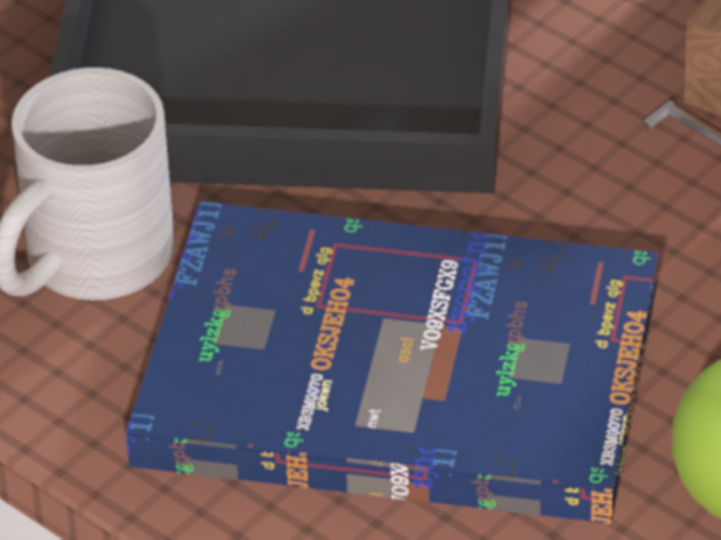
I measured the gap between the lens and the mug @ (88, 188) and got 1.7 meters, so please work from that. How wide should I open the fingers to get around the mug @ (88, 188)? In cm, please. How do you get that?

Depth = 170.0 cm (as stated)
Edges: (19, 184), (168, 184)
Size in pixels = 168 − 19 = 149 px
Focal length ≈ 4000 px
True size = depth × size in pixels / focal length = 170.0 × 149 / 4000 = 6.3 cm
